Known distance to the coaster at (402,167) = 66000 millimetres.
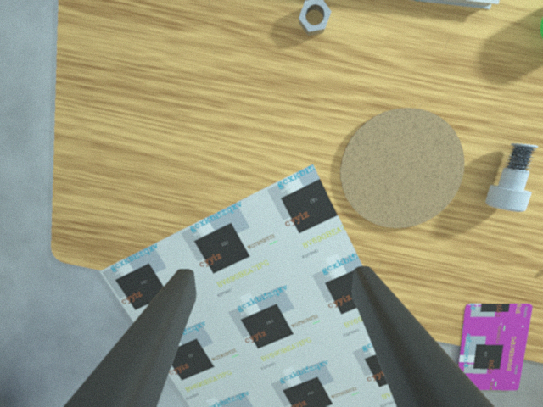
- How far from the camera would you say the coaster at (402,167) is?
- I think there's been a mix-up: it looks like 240 millimetres, not 66000 millimetres.
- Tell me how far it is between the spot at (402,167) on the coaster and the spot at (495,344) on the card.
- 180 millimetres.
